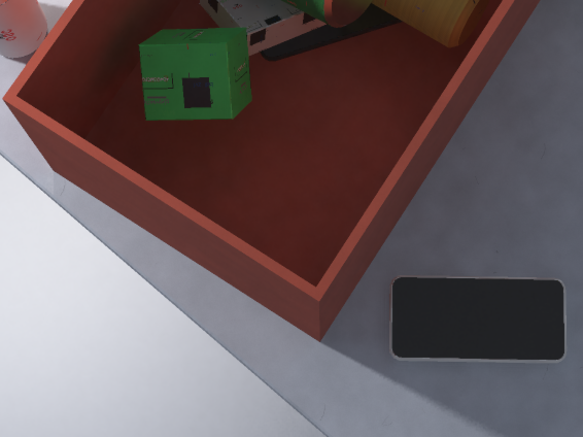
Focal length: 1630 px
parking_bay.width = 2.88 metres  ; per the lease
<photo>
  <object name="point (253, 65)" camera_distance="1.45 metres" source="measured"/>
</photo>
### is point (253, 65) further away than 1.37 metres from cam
Yes

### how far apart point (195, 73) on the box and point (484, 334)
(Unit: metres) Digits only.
0.33

